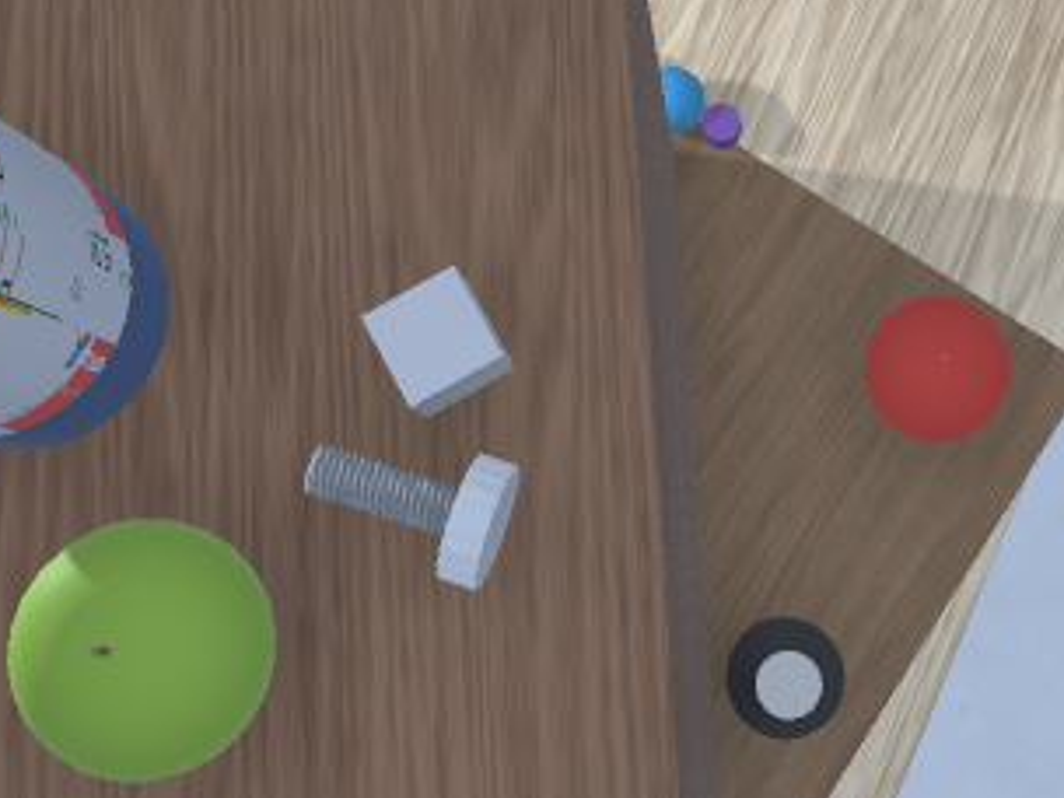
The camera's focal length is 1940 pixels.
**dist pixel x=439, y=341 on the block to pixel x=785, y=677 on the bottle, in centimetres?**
About 37.4 centimeters, straight-line.

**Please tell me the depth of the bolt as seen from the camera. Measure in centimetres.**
The bolt sits about 57.2 centimeters away.

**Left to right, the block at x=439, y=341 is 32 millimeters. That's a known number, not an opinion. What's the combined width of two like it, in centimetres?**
It works out to 6.4 centimeters.

